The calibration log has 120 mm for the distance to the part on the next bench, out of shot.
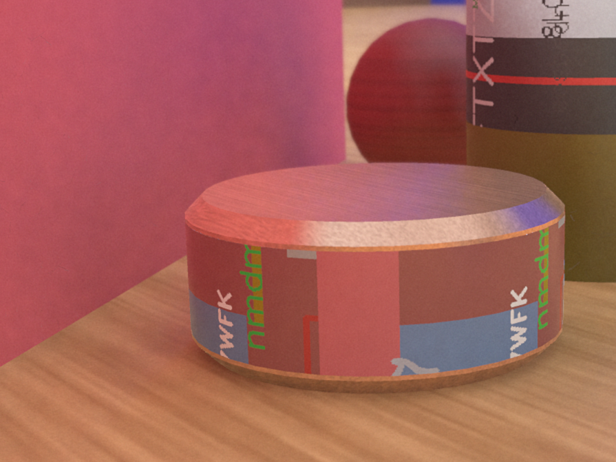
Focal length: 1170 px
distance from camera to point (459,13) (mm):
3138
